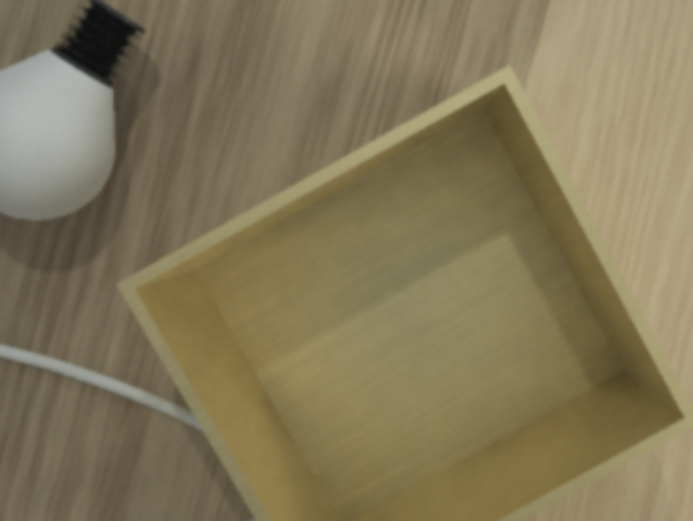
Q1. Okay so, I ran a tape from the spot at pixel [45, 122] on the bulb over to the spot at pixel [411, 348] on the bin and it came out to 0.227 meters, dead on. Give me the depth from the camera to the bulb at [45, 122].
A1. ~0.462 meters.

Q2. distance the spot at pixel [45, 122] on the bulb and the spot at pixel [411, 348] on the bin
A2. 0.227 meters.

